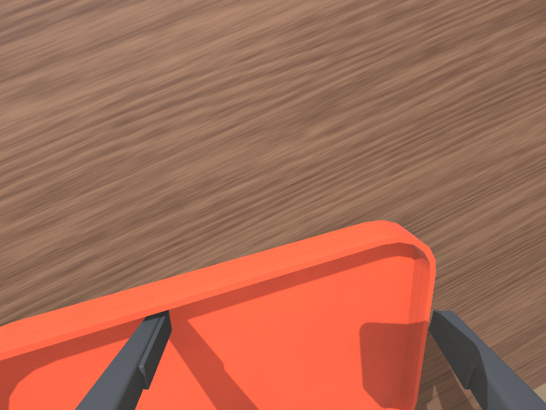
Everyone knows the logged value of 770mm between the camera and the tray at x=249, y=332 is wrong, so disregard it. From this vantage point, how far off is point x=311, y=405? 178mm
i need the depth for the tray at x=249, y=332 140mm
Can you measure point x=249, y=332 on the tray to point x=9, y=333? 86mm
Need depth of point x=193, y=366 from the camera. 139mm
